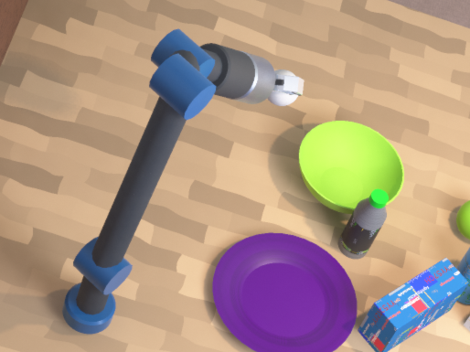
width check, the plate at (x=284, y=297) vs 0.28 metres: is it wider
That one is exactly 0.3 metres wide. yes
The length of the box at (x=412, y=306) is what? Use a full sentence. The span of the box at (x=412, y=306) along its longest direction is 0.24 metres.
